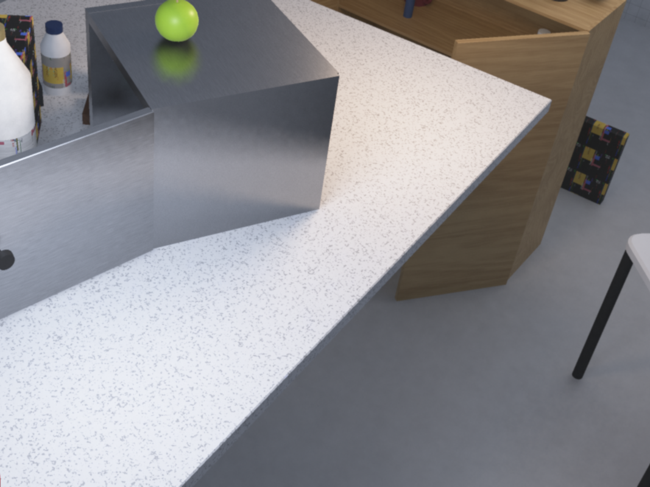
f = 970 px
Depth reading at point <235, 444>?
I'd estimate 2.22 meters.
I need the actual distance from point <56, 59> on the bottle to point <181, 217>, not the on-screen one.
0.45 meters or so.
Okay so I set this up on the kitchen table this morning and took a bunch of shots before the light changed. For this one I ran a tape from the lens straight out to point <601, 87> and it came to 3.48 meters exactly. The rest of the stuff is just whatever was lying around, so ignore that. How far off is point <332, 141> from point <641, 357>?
Straight line: 1.22 meters.
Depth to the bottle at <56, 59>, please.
It's 1.62 meters away.
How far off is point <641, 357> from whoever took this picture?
2.47 meters from the camera.
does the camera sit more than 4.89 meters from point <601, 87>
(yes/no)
No.
